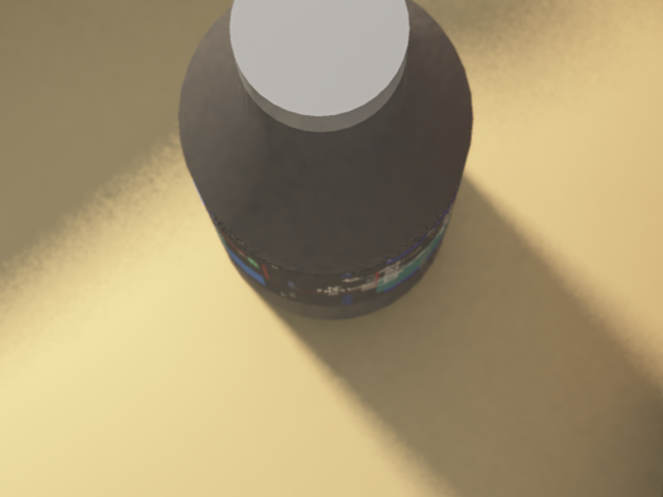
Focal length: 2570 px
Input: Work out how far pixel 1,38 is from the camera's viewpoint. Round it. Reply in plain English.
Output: Somewhere near 0.66 m.
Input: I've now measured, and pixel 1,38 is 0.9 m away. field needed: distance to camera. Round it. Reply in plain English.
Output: Depth: 0.9 m.
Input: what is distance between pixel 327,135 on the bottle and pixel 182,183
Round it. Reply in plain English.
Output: Straight line: 0.29 m.
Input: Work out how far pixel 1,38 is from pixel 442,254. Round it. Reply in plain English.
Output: Straight line: 0.17 m.
